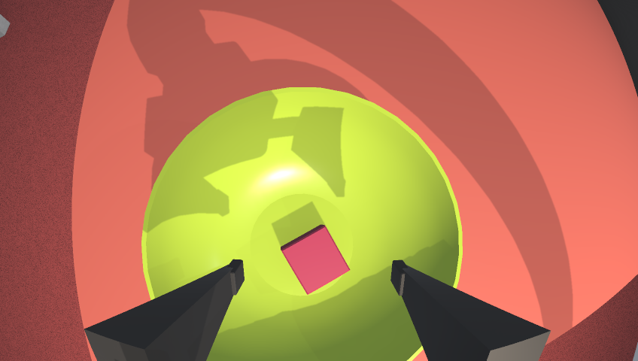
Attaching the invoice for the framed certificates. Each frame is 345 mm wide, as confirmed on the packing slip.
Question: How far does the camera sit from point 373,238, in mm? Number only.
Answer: 203

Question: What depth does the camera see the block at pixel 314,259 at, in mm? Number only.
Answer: 177

